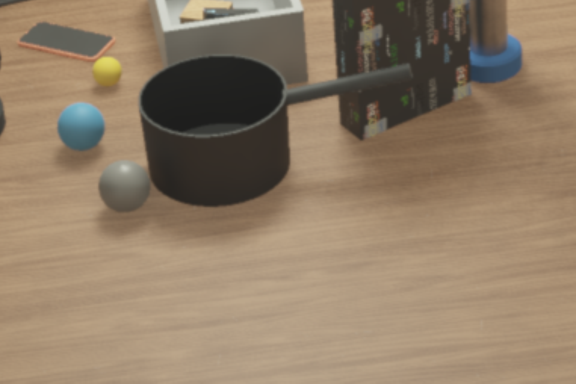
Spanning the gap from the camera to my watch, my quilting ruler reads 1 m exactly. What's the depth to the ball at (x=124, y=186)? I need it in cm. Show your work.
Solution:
Physical size ≈ 6.7 cm
Opposite edges: (106, 204), (142, 168)
Size in pixels = sqrt((142 - 106)^2 + (204 - 168)^2) = 51 px
Focal length ≈ 2030 px
Distance from the camera = focal length * physical size / size in pixels = 2030 * 6.7 / 51 = 266.7 cm
